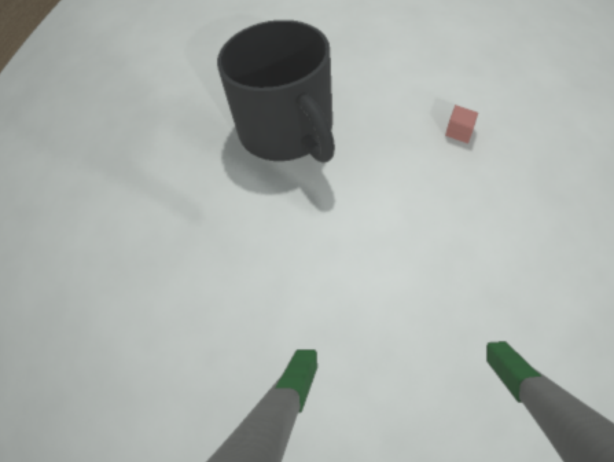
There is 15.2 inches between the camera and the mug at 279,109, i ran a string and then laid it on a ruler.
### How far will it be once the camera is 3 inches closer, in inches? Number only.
12.2

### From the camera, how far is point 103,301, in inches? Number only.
15.7

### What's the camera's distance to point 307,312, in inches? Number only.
14.9

